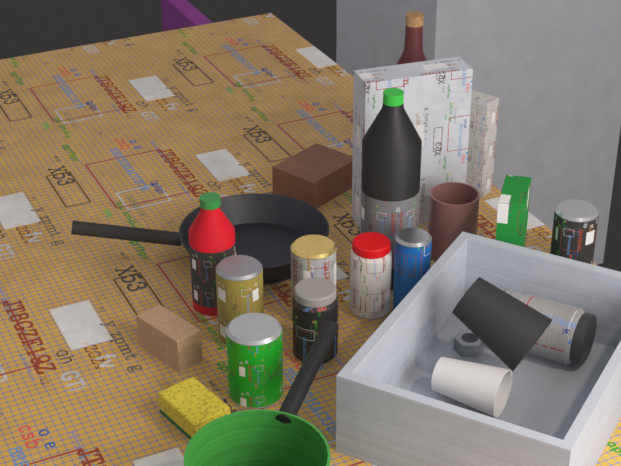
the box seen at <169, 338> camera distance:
1.76 metres
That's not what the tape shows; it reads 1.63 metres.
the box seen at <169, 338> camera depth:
1.63 metres
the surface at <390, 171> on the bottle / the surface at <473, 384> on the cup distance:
0.33 metres
